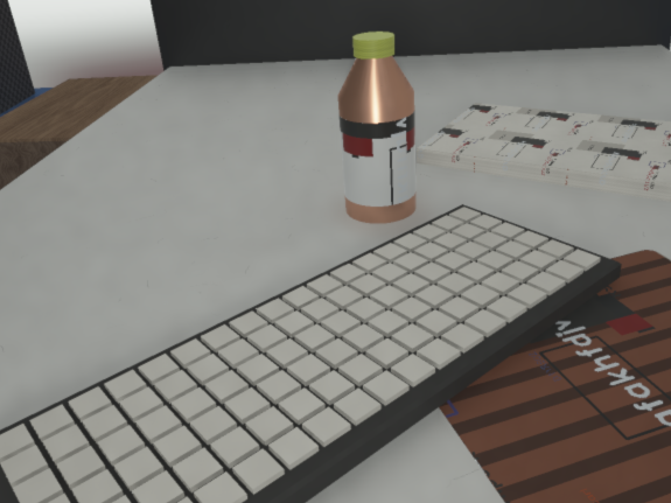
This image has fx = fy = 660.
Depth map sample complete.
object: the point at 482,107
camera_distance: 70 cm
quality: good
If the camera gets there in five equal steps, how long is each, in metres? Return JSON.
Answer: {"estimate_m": 0.14}
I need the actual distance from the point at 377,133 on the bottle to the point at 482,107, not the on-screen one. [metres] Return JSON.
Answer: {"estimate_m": 0.266}
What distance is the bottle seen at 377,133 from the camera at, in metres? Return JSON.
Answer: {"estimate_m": 0.477}
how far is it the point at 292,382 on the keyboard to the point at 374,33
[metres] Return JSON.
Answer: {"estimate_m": 0.275}
